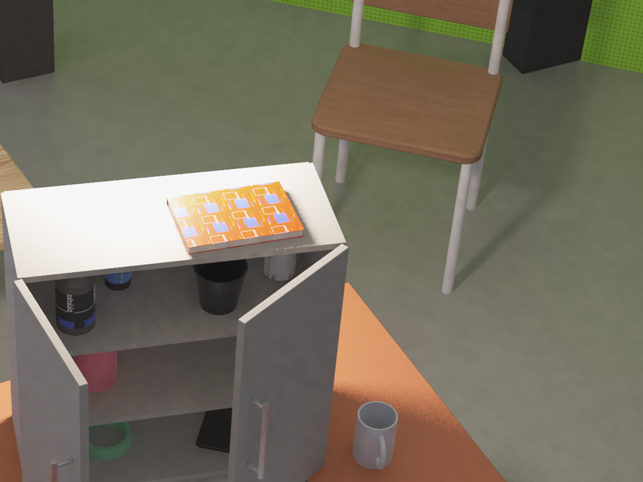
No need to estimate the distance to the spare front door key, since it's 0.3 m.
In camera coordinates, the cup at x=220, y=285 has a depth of 2.8 m.
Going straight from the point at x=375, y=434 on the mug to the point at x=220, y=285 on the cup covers 0.4 m.
